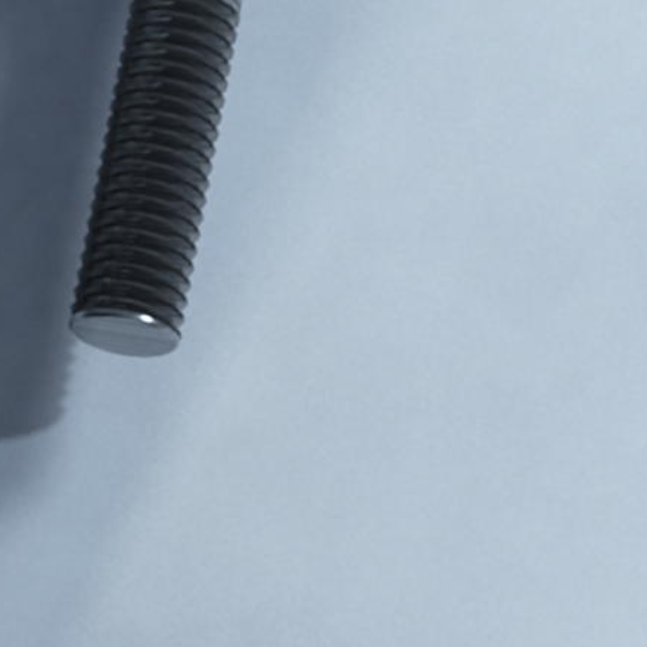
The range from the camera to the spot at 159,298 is 46.4 cm.
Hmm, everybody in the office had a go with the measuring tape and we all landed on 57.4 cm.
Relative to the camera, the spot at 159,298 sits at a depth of 57.4 cm.
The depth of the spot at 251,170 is 61.5 cm.
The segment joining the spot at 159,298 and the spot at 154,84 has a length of 3.9 cm.
